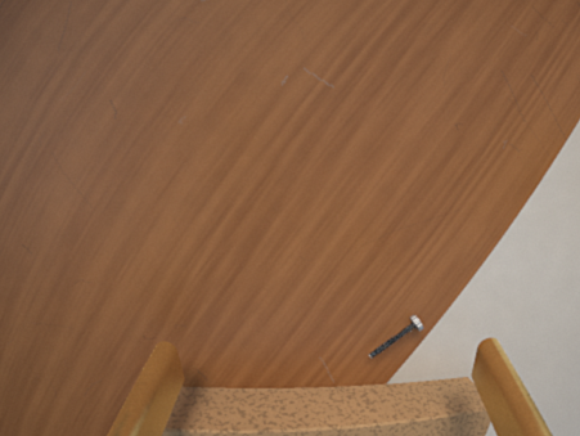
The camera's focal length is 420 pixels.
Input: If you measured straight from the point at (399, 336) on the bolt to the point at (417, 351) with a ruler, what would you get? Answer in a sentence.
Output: In the real scene, the point at (399, 336) on the bolt and the point at (417, 351) are separated by 1.9 cm, point to point.
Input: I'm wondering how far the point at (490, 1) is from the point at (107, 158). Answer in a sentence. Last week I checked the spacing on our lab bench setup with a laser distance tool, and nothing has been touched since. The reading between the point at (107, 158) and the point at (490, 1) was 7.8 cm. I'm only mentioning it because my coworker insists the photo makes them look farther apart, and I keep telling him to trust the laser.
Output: A straight line from the point at (107, 158) to the point at (490, 1) would be 7.8 cm long.
